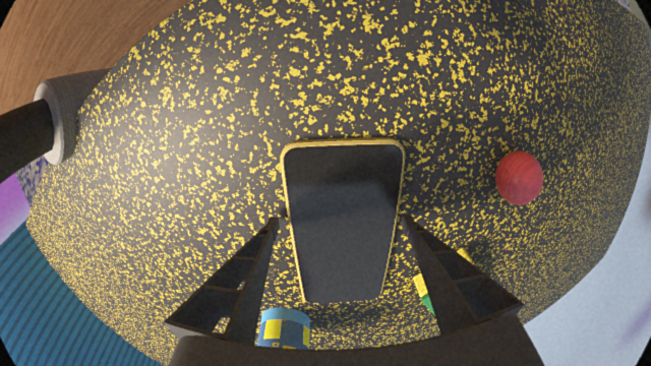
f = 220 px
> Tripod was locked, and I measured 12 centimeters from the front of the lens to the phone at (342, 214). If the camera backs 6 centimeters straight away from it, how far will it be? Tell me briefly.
That would be 18 centimeters.
